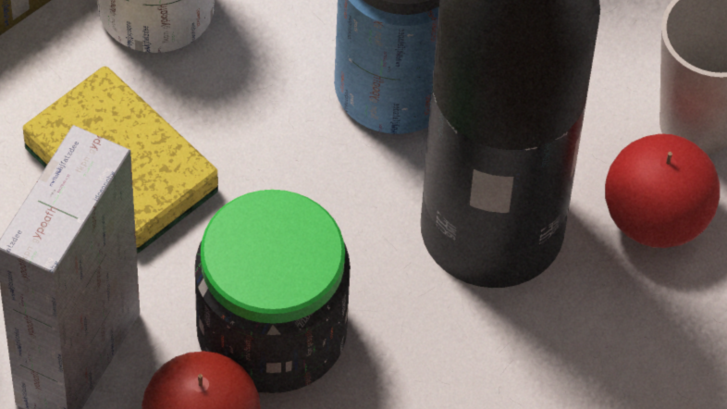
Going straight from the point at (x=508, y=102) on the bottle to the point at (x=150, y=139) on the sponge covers 28 centimeters.
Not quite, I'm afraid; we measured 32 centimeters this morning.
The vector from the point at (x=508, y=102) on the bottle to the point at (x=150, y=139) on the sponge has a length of 32 centimeters.
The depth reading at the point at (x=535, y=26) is 196 centimeters.
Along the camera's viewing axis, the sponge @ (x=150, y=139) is 222 centimeters out.
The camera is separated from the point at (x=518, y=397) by 215 centimeters.
